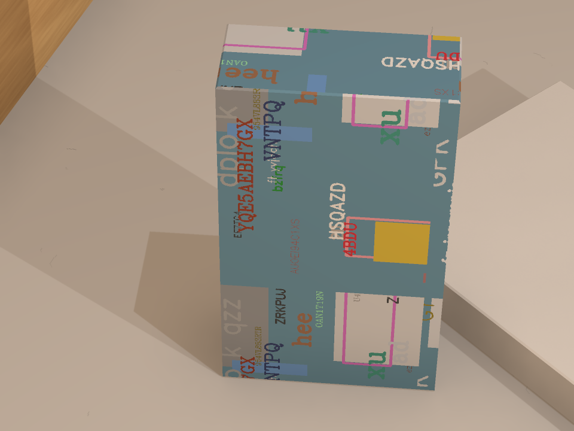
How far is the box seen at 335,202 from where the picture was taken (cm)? Approximately 72.5 cm
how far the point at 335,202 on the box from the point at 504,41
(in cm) Approximately 28.7 cm
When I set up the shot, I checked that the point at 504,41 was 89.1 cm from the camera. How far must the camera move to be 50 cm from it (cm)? 39.1 cm
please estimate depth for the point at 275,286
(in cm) Approximately 69.1 cm
